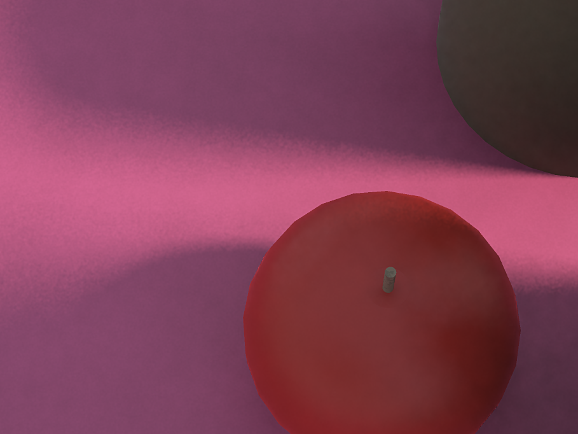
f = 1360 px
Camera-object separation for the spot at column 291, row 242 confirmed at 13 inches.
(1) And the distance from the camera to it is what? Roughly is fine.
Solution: 13 inches
